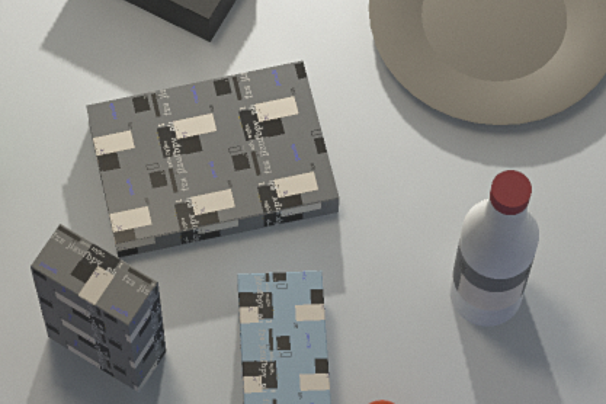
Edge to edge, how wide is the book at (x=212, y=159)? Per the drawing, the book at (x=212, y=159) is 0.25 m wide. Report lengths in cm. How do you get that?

True size ≈ 25.0 cm (given)
No estimate is needed, so the answer is 25.0 cm.
